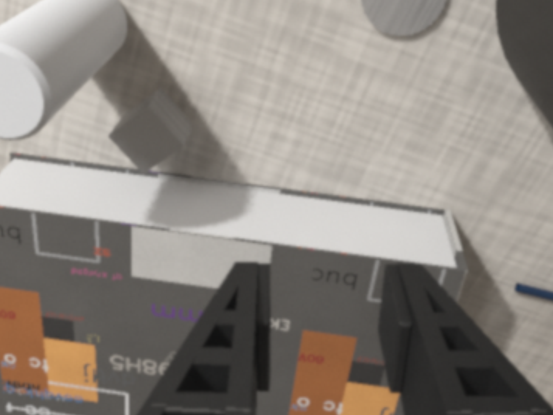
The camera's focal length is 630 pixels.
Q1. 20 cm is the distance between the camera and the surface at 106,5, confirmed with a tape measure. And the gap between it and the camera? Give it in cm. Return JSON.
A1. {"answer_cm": 20}

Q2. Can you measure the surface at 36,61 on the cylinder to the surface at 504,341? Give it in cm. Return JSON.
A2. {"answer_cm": 22.3}

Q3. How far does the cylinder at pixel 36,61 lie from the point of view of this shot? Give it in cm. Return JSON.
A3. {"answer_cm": 15.3}

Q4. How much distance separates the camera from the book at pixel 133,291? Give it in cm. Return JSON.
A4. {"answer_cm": 23}

